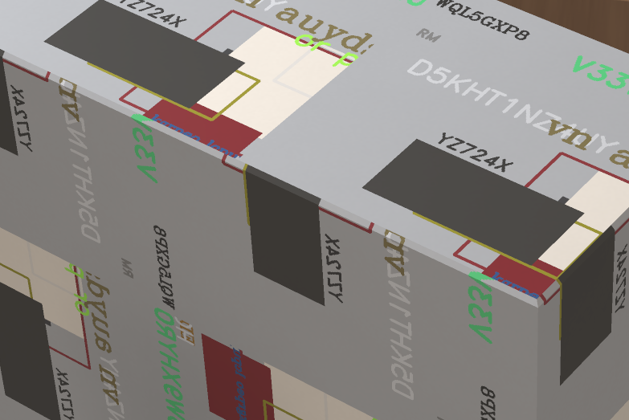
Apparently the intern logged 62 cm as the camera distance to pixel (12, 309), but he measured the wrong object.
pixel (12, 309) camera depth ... 50 cm
